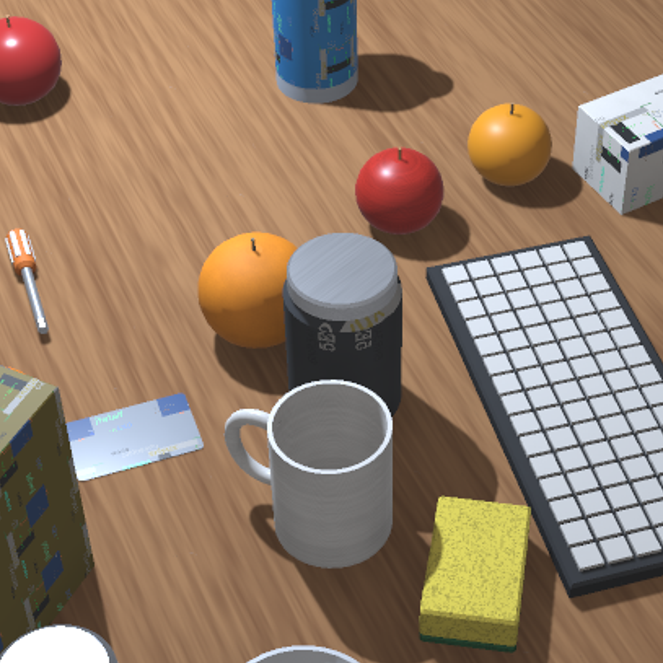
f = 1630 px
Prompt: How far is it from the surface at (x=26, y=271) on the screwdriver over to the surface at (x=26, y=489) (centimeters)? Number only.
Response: 32.3

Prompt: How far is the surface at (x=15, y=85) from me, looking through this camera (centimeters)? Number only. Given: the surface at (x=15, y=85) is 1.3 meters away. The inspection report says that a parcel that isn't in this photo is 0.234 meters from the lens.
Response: 130

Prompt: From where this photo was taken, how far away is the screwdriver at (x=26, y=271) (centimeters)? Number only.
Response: 118

